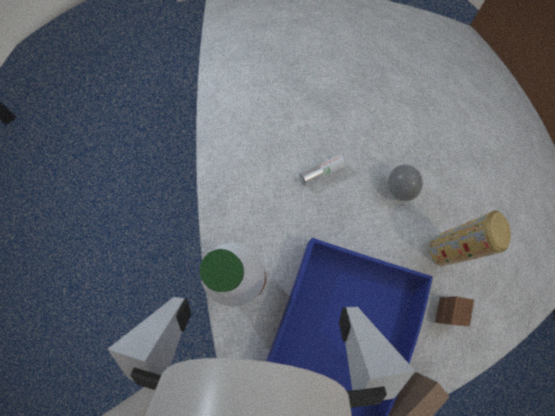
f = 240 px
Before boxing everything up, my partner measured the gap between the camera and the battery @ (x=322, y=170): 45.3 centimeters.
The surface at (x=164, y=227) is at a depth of 128.9 centimeters.
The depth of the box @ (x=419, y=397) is 28.2 centimeters.
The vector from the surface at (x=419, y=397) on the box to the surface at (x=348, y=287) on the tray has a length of 25.5 centimeters.
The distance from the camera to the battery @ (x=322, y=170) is 45.3 centimeters.
